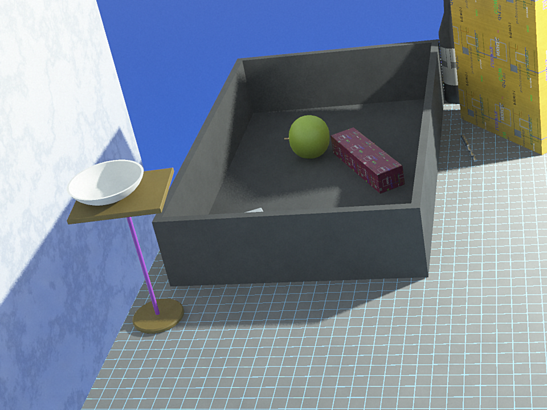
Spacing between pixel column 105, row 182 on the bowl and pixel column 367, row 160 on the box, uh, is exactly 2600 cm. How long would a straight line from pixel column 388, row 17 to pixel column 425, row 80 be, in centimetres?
285 cm.
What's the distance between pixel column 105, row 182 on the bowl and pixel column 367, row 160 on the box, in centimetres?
Roughly 50 cm. The 2600 cm figure must have the wrong number or unit.
